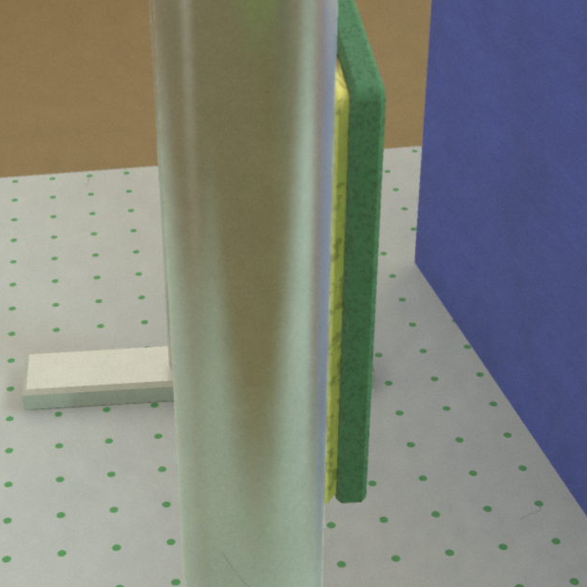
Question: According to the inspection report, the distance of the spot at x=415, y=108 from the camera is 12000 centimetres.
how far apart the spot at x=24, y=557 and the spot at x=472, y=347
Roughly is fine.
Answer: That's roughly 24 centimetres.

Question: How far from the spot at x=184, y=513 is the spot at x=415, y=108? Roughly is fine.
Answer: approx 242 centimetres

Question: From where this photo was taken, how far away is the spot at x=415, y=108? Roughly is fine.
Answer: That 12000 centimetres doesn't fit this picture. I'd estimate 262 centimetres.

